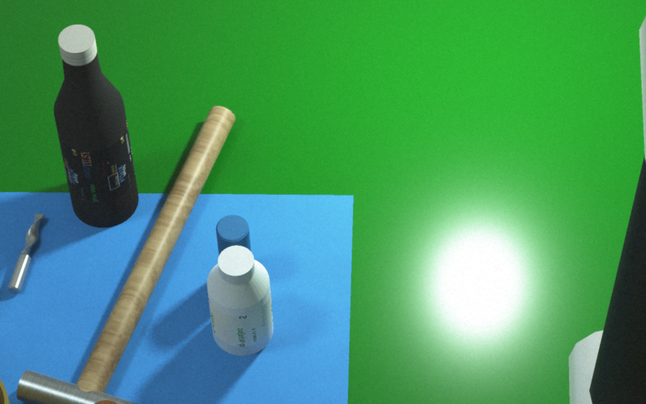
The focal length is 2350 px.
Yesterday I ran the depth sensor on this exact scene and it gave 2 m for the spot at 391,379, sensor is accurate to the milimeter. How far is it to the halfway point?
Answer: That comes to 1 m.
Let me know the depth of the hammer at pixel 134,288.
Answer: 2 m from the camera.
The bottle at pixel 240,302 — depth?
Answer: Depth: 2 m.
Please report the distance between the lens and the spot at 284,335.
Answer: It's 2 m away.
